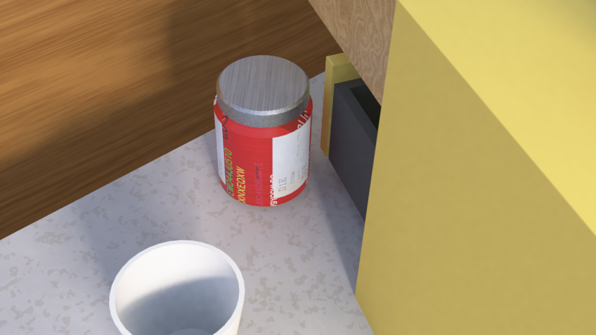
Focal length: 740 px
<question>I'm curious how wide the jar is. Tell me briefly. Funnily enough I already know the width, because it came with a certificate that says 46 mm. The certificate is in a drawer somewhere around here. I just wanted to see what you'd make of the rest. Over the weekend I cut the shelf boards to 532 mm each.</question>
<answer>You said it's 46 mm.</answer>
